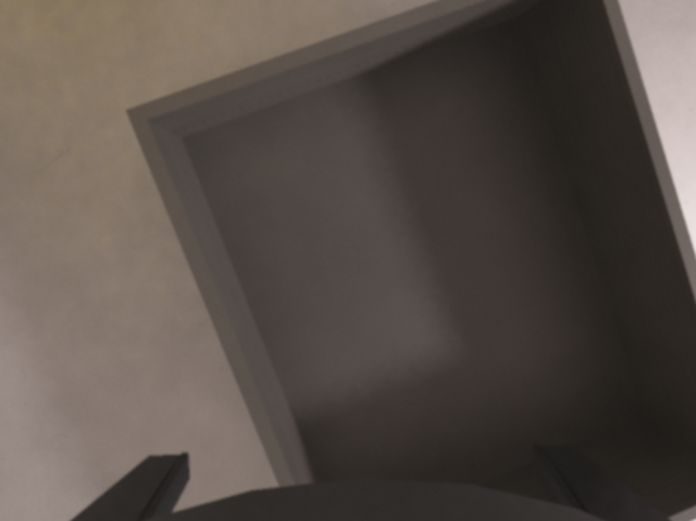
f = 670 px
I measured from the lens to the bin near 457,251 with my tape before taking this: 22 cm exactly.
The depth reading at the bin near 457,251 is 22 cm.
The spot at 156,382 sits 21.8 cm from the camera.
